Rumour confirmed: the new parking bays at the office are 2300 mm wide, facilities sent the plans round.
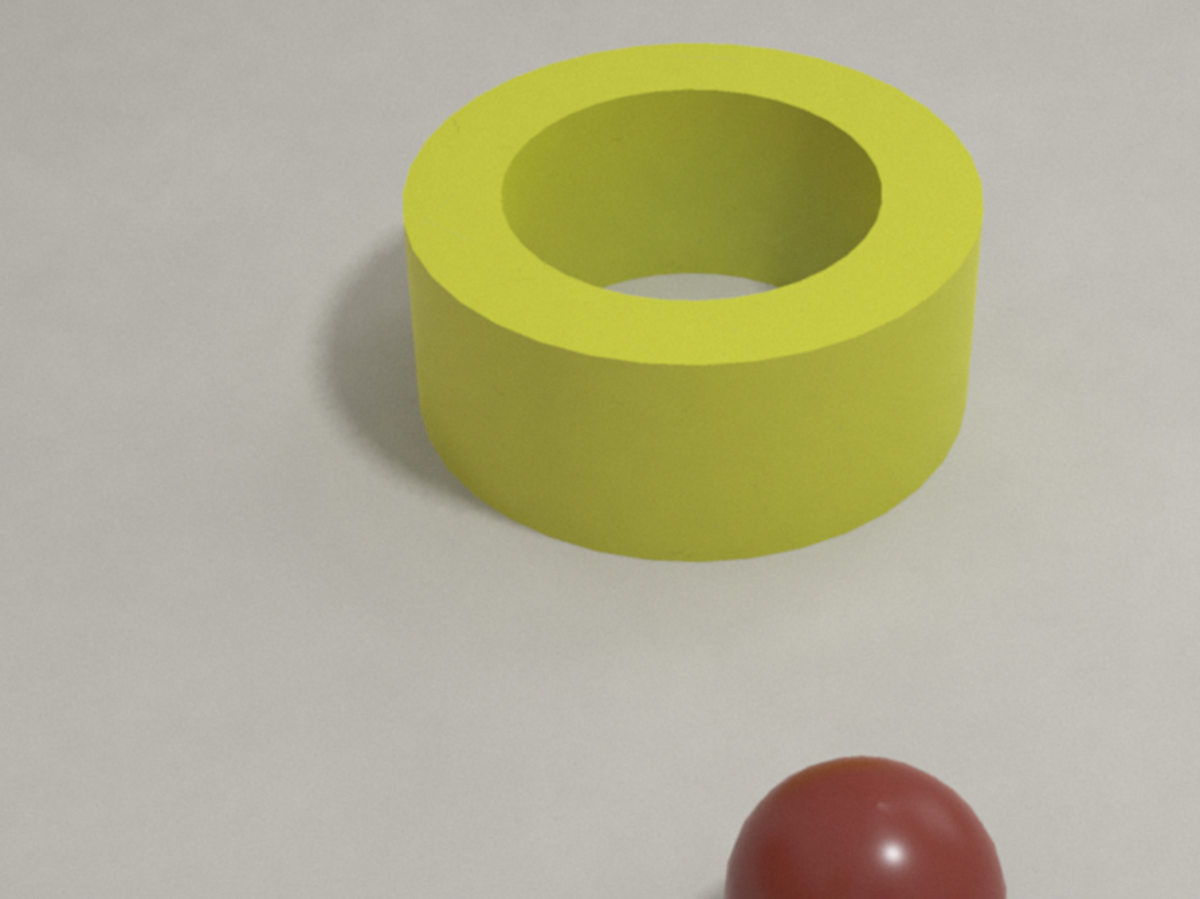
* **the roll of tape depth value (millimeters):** 428
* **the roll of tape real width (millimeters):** 110
